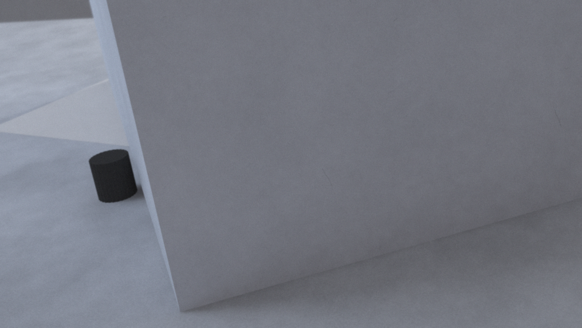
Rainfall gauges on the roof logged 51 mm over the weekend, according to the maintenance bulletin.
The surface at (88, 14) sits 3238 mm from the camera.
